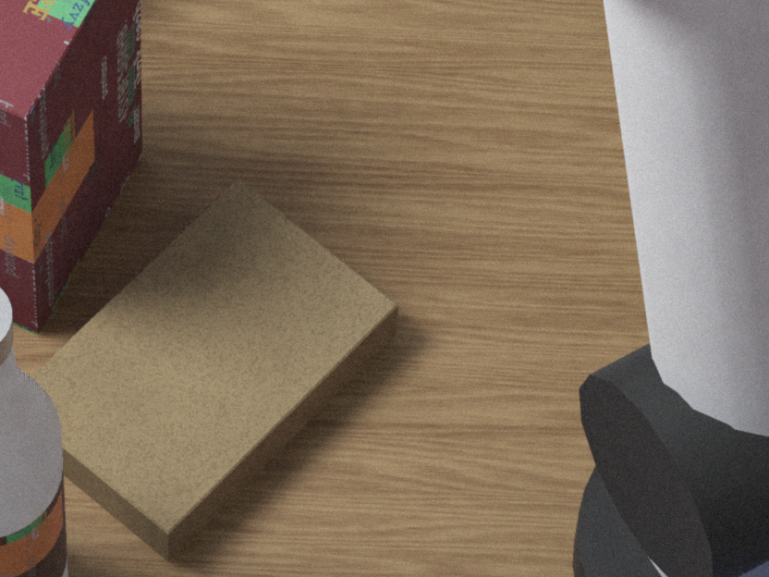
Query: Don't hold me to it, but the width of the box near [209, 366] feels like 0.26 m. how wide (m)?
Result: 0.09 m
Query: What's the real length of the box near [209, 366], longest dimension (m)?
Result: 0.14 m
